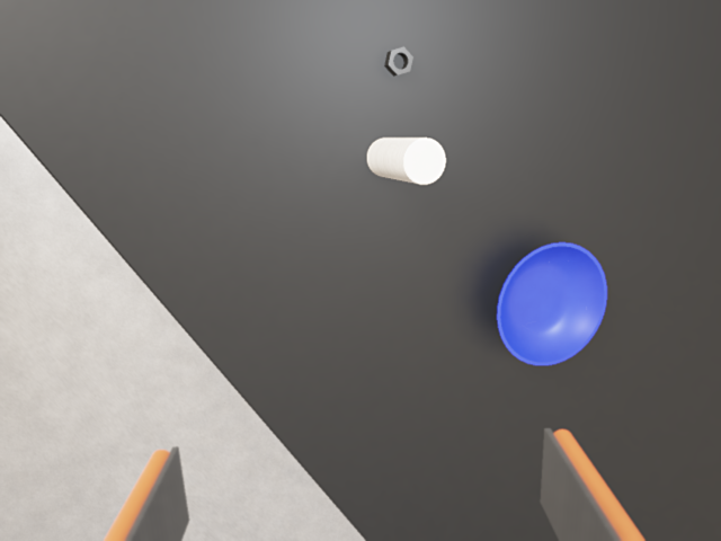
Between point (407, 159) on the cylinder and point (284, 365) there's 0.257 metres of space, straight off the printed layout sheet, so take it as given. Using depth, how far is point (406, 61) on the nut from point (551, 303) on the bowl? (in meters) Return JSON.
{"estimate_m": 0.329}
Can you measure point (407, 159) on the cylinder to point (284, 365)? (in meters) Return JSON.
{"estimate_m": 0.257}
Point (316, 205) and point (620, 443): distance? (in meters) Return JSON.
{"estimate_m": 0.538}
